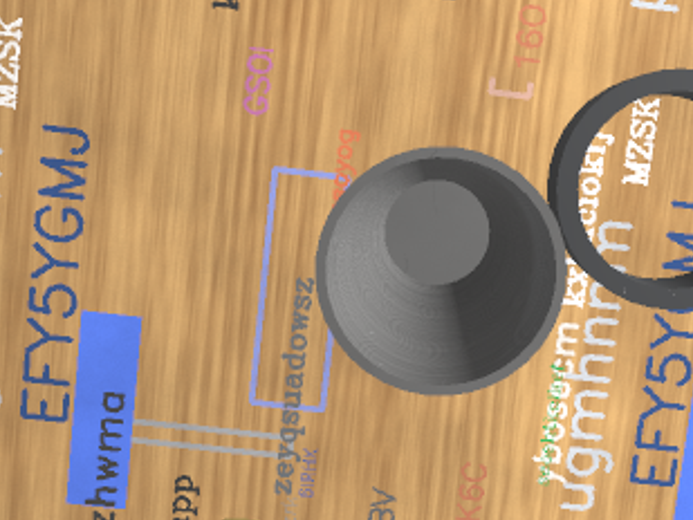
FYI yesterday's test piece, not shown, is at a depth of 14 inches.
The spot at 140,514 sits 13.8 inches from the camera.
